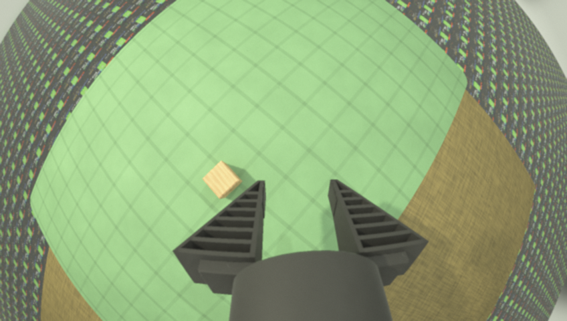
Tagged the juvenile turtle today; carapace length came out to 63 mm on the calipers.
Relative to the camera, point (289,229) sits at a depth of 188 mm.
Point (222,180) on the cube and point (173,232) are 76 mm apart.
